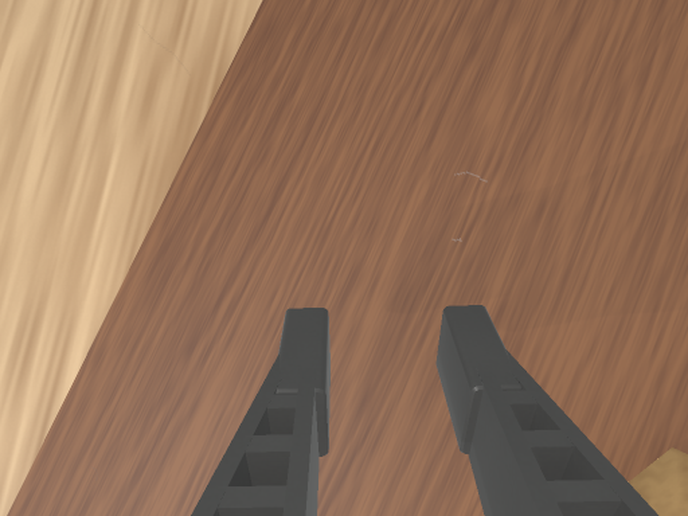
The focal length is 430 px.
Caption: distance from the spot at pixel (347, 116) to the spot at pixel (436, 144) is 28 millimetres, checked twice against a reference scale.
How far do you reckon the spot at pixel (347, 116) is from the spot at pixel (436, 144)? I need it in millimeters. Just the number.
28
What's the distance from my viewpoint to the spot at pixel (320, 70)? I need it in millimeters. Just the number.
132
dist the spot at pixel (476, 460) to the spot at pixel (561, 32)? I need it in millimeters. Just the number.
119
